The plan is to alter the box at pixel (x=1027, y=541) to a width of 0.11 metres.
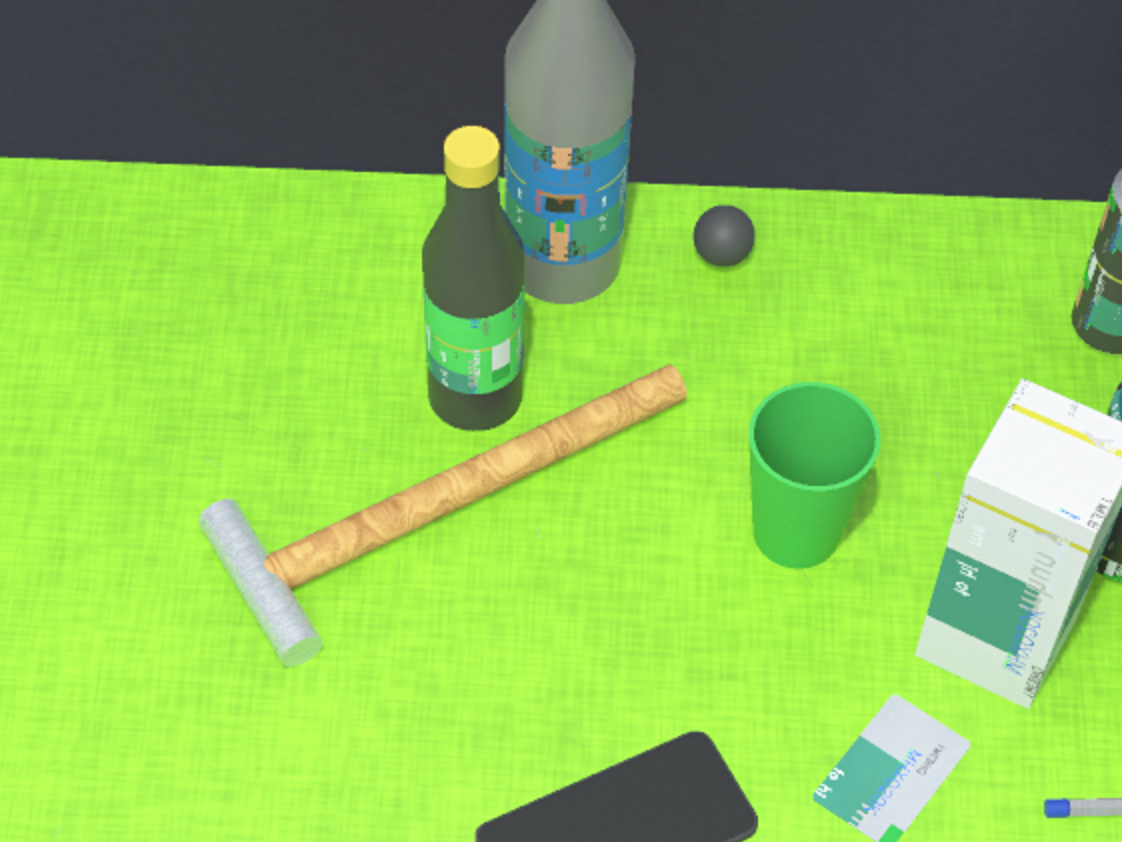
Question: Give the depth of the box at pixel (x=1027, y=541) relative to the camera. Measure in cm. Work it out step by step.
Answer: True span: about 7.7 cm
Edges: (957, 516), (1094, 571)
Span in the image = sqrt((1094 - 957)^2 + (571 - 516)^2) = 148 px
Focal length: about 2490 px
Depth = focal length * true span / span in the image = 2490 * 7.7 / 148 = 129.5 cm
